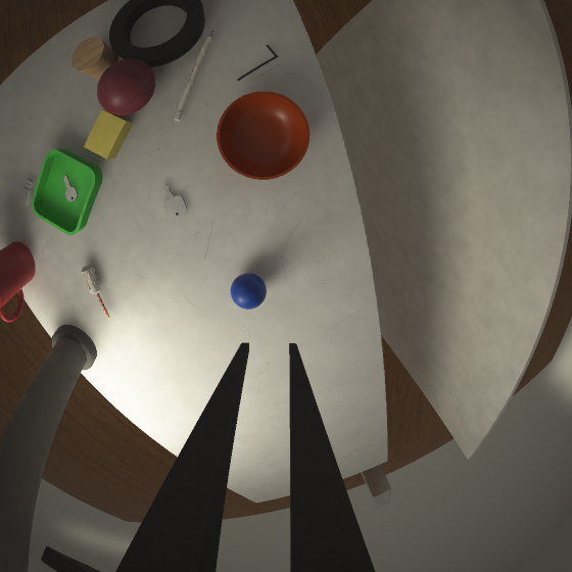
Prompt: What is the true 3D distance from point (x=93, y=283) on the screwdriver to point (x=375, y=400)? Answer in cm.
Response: Roughly 62 cm

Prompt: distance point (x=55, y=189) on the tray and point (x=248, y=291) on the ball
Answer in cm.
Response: Roughly 31 cm

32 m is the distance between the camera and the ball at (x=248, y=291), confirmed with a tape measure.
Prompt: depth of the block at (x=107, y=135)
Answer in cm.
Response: Roughly 22 cm

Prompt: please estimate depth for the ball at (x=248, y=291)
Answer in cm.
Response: I think there's been a mix-up: it looks like 32 cm, not 32 m.

